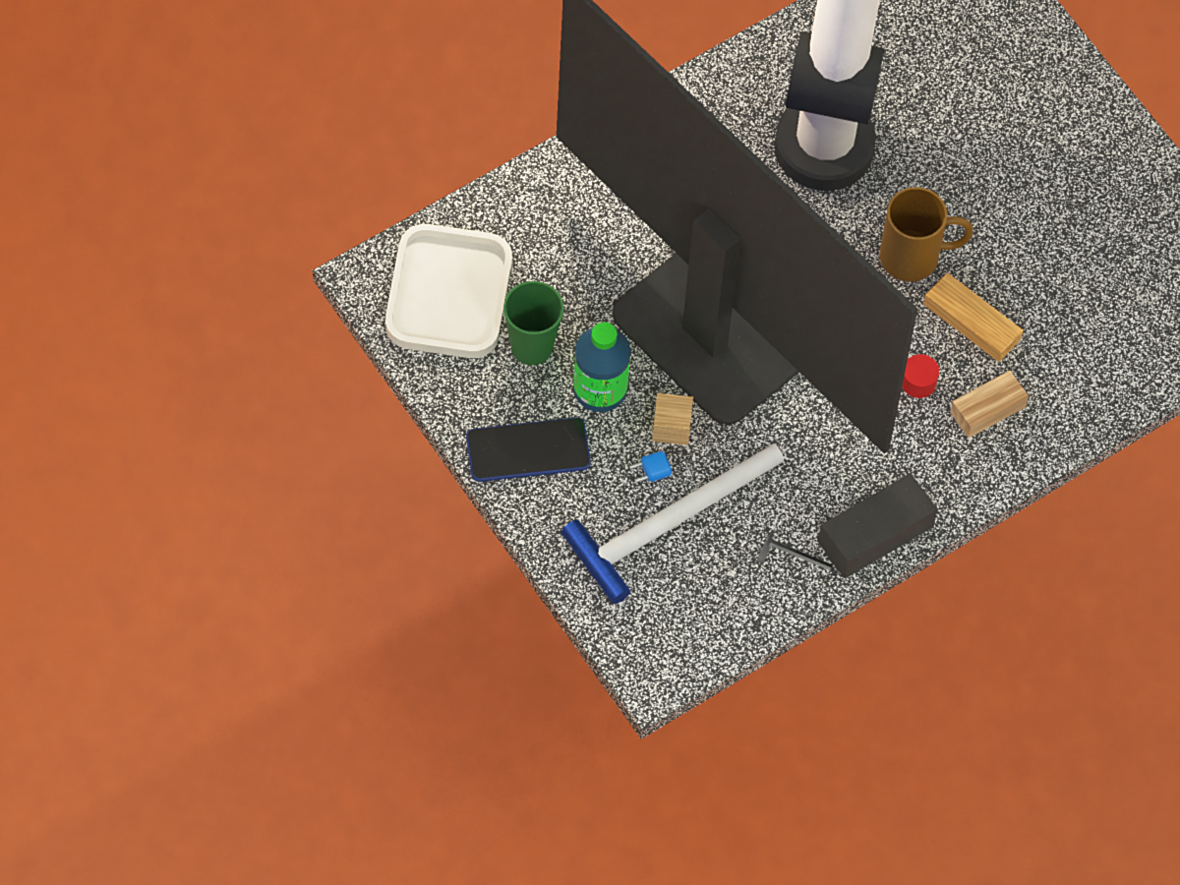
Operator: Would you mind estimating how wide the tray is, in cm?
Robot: 14
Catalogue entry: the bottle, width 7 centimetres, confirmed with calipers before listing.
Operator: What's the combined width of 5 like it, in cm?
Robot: 35
